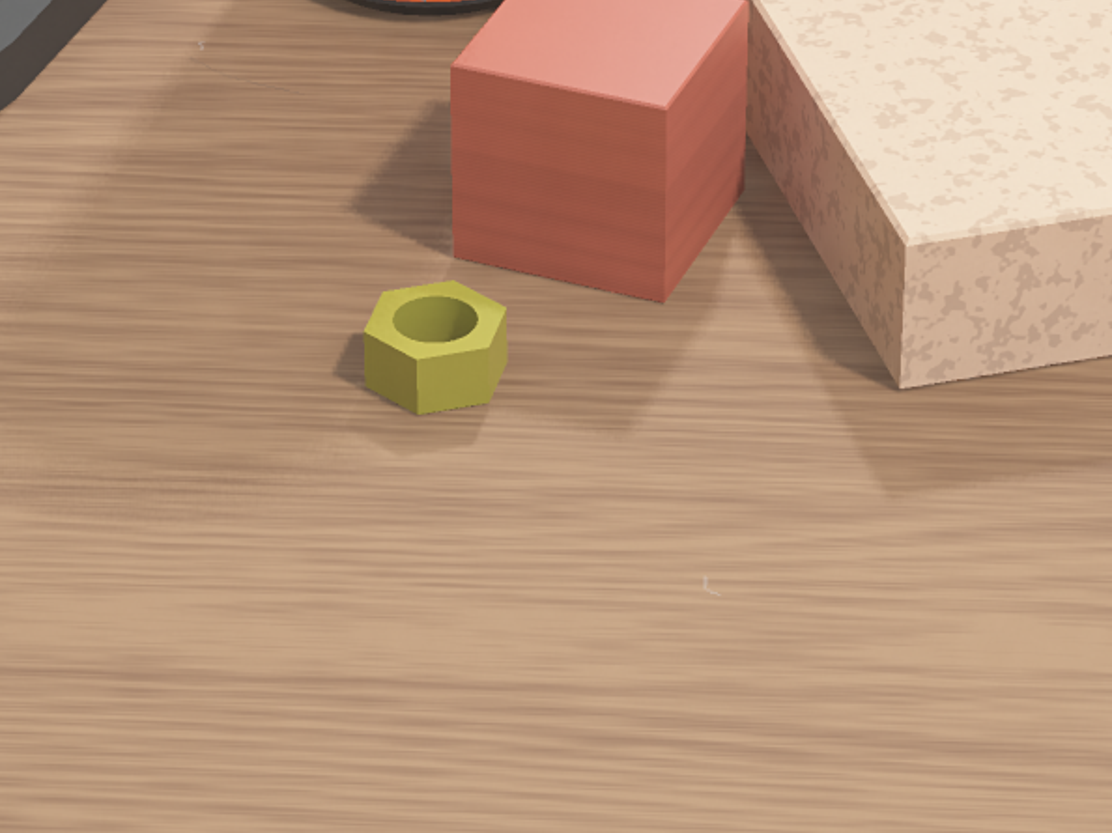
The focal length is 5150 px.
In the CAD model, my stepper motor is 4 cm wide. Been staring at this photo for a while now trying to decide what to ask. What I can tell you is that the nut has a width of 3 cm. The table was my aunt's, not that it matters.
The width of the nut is 3 cm.
